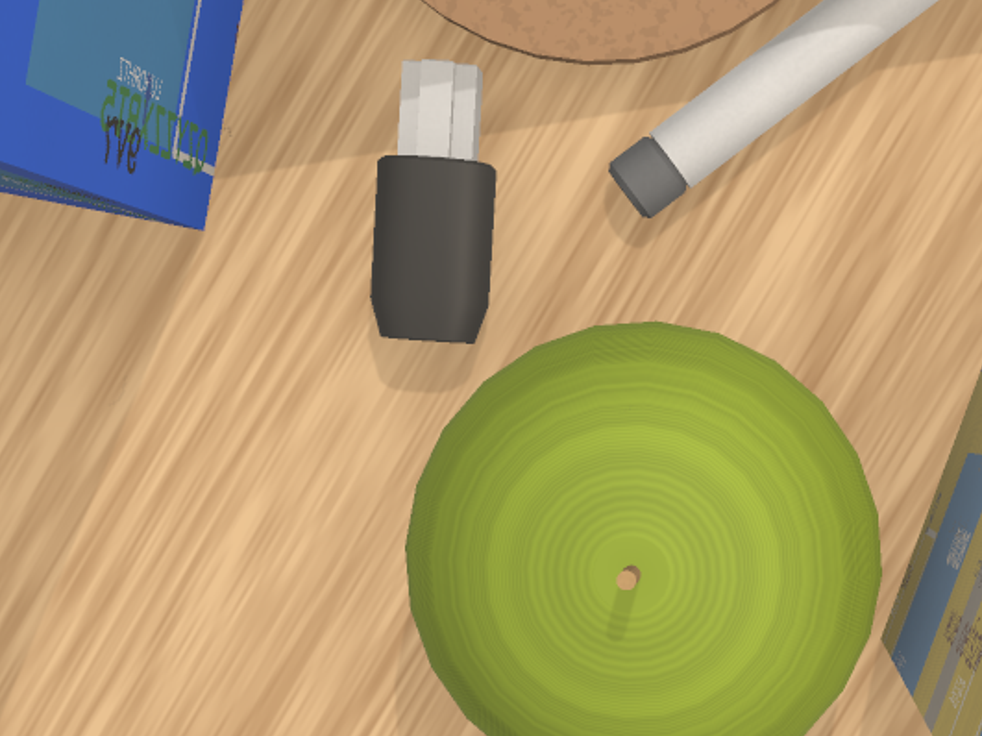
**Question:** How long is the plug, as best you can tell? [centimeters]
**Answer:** It's about 4.3cm long.

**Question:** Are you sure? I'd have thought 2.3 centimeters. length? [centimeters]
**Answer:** Approximately 4.3cm.

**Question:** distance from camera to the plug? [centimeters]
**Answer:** The camera is 31.7cm from the plug.

